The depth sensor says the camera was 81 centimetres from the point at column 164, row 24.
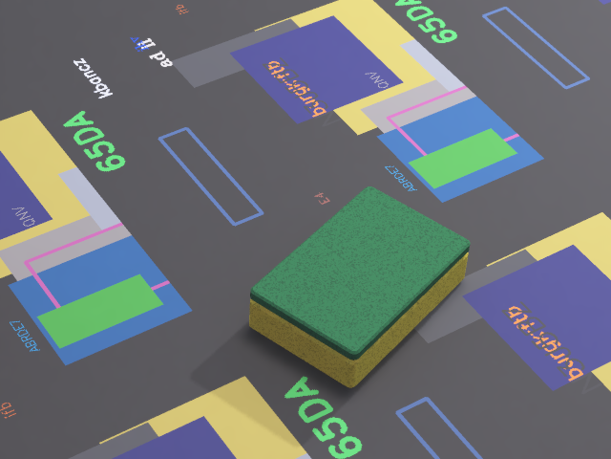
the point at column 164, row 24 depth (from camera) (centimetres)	81
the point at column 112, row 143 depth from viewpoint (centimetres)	75
